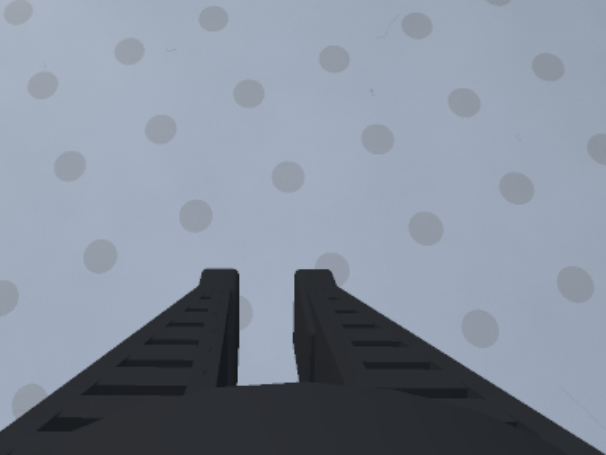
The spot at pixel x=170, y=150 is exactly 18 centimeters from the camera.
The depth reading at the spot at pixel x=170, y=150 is 18 centimeters.
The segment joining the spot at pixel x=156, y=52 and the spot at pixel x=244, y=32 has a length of 3.9 centimeters.
